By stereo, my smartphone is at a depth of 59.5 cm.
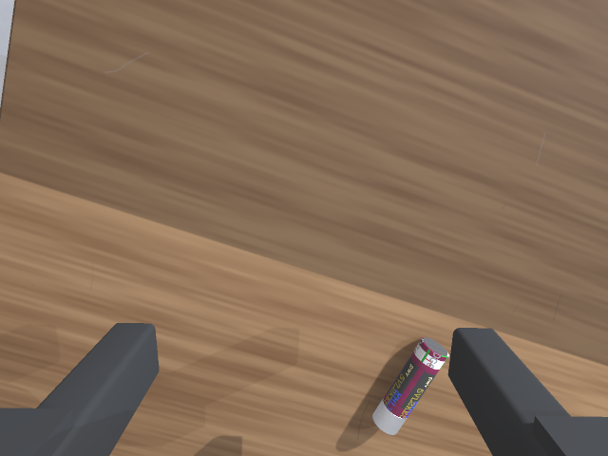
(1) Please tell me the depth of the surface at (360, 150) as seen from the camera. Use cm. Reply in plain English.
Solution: I'd say 17 cm.
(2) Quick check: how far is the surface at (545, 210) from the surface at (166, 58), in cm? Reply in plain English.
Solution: Straight line: 17.5 cm.
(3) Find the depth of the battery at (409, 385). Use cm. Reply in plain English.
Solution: Somewhere near 19 cm.
